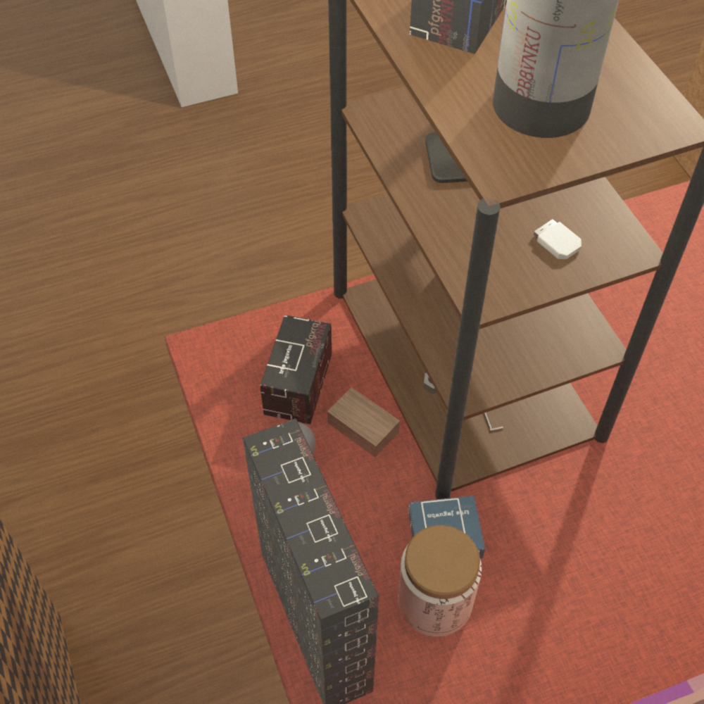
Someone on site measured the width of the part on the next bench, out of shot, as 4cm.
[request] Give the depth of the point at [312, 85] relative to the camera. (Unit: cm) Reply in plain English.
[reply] Relative to the camera, the point at [312, 85] sits at a depth of 287.1 cm.
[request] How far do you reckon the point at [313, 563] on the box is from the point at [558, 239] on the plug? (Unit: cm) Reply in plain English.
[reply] The Euclidean distance from the point at [313, 563] on the box to the point at [558, 239] on the plug measures 40.7 cm.
